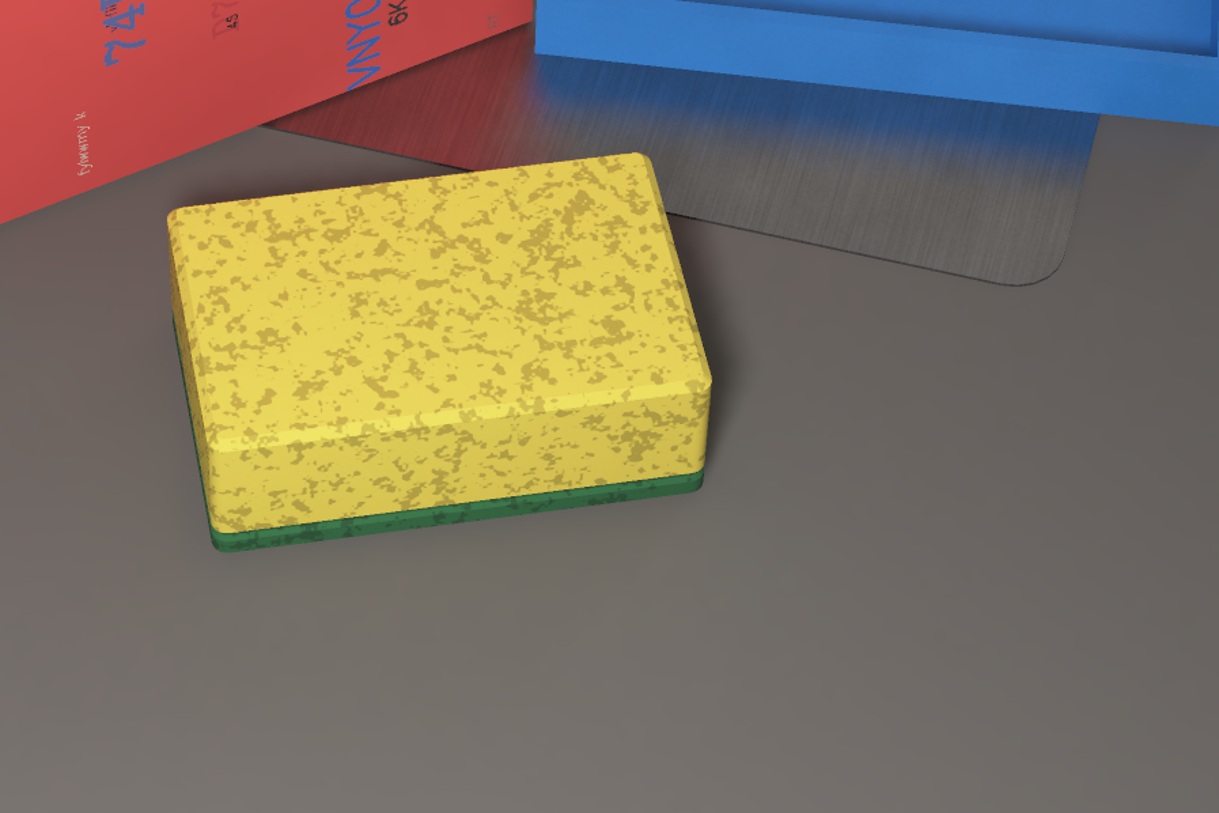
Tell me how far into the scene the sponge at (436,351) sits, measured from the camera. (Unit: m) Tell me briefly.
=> I'd estimate 0.965 metres.
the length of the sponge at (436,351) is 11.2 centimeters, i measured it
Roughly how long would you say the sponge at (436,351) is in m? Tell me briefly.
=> 0.112 metres.
